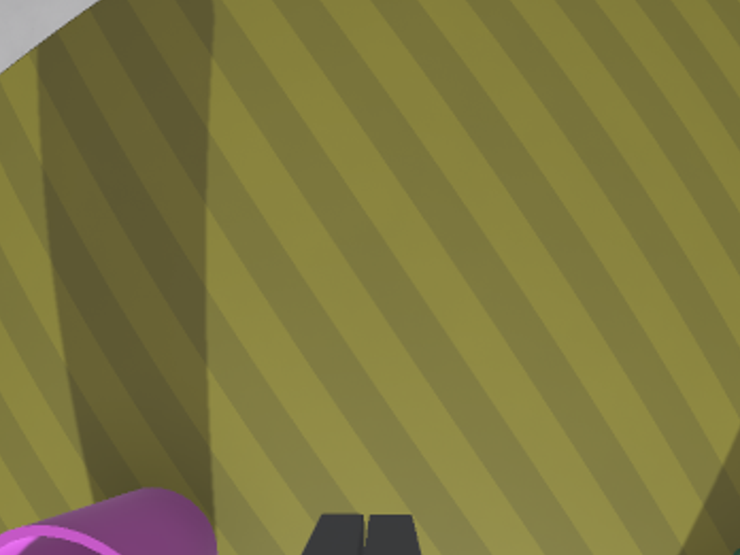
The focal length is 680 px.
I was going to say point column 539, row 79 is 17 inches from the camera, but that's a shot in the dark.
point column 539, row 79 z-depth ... 10 inches
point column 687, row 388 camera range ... 10 inches
